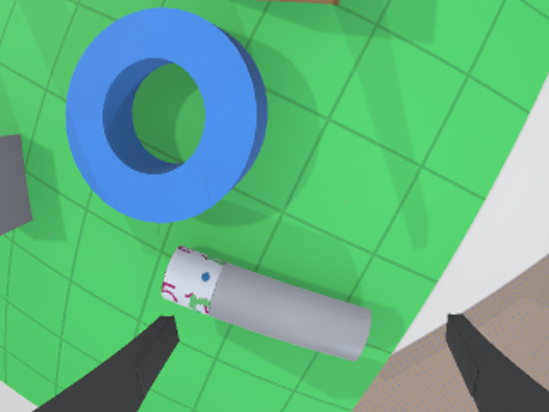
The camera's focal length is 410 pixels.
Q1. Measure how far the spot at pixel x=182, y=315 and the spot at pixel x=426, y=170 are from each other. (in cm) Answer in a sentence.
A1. The segment joining the spot at pixel x=182, y=315 and the spot at pixel x=426, y=170 has a length of 10 centimeters.

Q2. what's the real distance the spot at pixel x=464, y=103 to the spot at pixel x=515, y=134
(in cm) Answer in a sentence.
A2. The segment joining the spot at pixel x=464, y=103 and the spot at pixel x=515, y=134 has a length of 2.1 centimeters.

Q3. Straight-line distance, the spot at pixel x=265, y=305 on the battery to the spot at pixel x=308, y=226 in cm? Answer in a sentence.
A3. In the real scene, the spot at pixel x=265, y=305 on the battery and the spot at pixel x=308, y=226 are separated by 2.8 centimeters, point to point.

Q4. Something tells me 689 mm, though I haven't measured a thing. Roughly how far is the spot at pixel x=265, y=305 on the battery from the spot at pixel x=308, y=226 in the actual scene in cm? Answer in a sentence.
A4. From the spot at pixel x=265, y=305 on the battery to the spot at pixel x=308, y=226 it is 2.8 centimeters.

